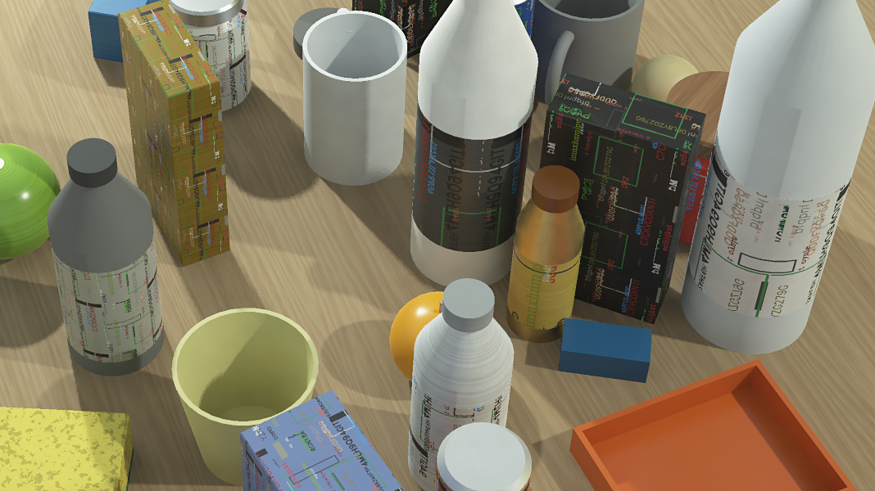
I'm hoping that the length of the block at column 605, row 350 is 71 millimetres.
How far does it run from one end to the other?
approx. 59 millimetres

